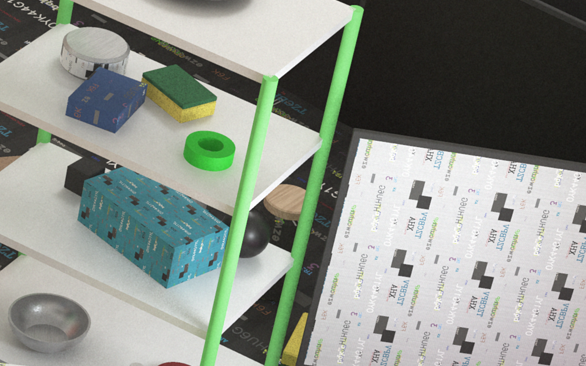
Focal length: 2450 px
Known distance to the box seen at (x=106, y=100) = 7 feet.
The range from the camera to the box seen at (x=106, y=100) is 7 feet.
